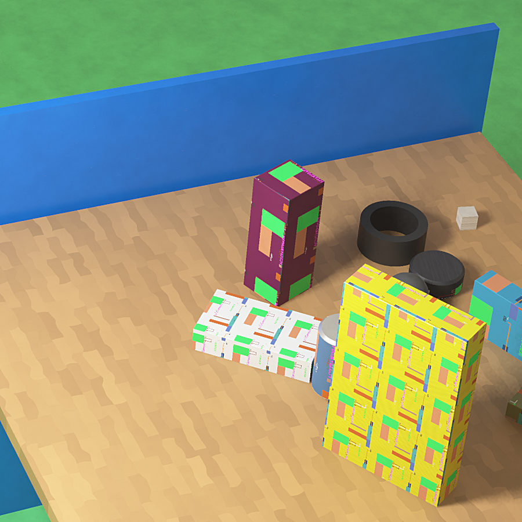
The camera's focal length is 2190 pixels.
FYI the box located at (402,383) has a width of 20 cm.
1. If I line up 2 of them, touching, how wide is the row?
40 cm
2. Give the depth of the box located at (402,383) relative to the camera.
about 292 cm
